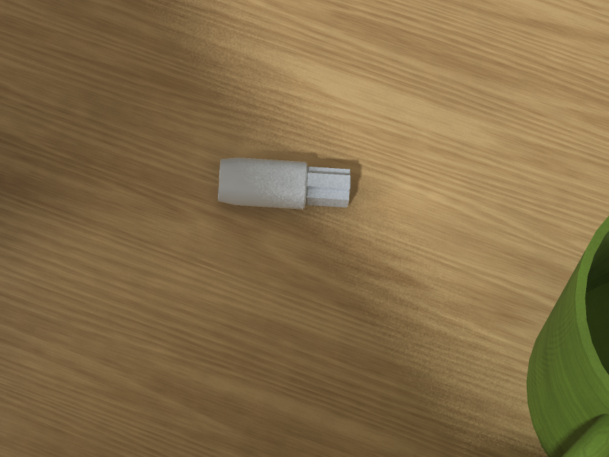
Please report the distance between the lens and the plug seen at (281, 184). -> Estimated at 69.7 centimetres.
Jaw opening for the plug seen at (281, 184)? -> Approximately 1.6 centimetres.
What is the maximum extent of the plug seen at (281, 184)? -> About 4.5 centimetres.
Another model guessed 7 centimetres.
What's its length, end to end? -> 4.5 centimetres end to end.
